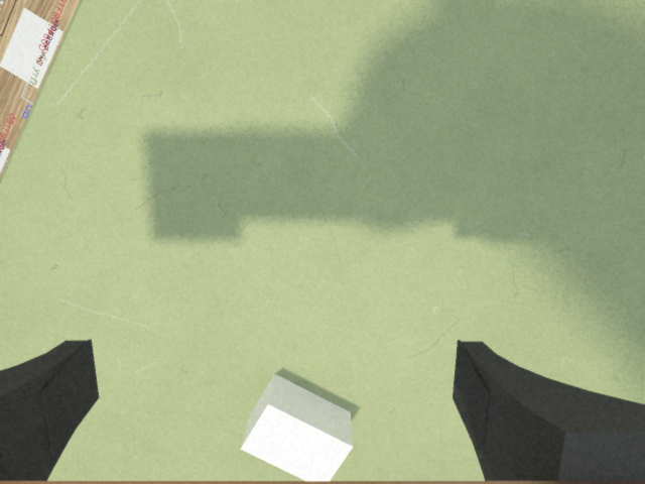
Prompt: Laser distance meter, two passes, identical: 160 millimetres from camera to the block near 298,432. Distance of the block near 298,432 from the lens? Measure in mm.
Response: 160

